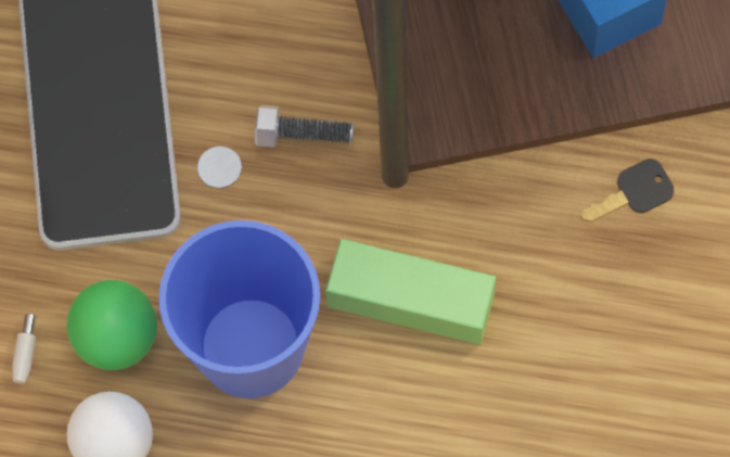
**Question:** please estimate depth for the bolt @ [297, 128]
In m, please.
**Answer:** 1.28 m

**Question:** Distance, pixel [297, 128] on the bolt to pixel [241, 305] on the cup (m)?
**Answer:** 0.09 m

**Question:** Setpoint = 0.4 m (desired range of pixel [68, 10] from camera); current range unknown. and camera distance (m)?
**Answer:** 1.31 m

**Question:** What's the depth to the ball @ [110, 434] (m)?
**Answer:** 1.2 m

